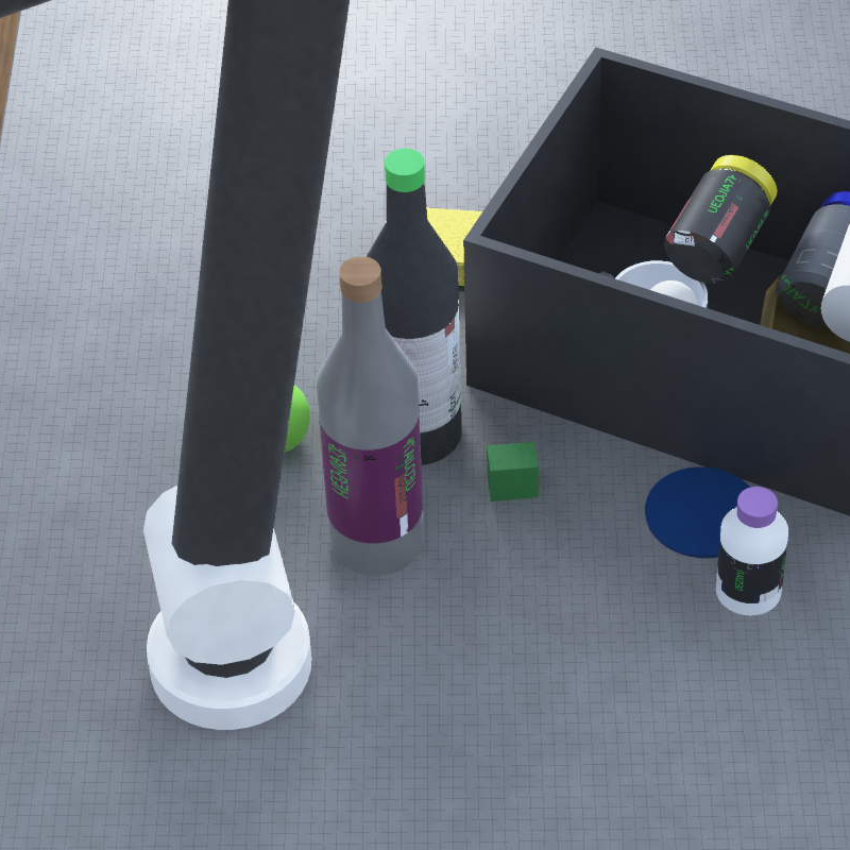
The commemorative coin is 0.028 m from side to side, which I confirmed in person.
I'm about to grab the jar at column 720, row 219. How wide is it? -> 0.06 m.
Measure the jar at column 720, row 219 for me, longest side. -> 0.11 m.
